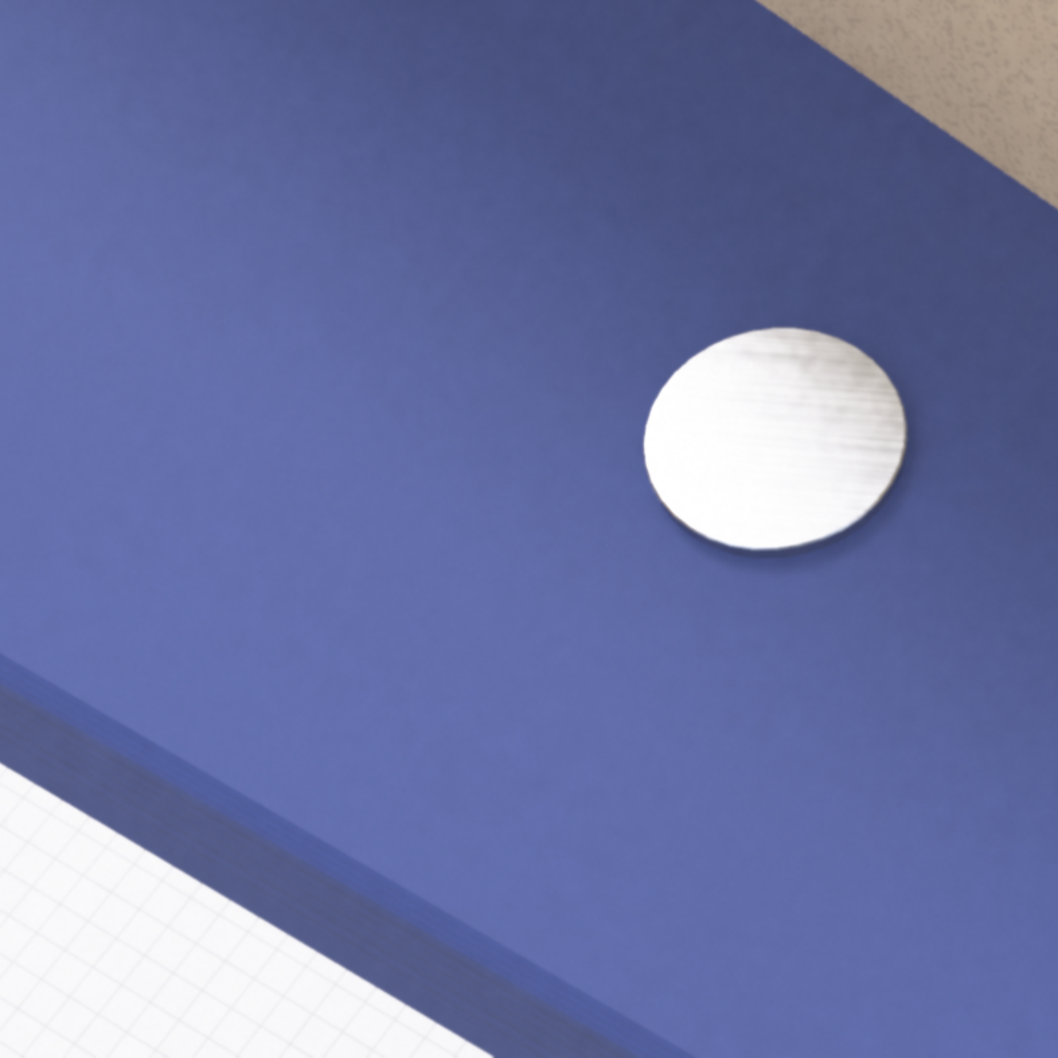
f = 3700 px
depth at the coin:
14.2 inches.
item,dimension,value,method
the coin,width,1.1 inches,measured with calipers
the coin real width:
1.1 inches.
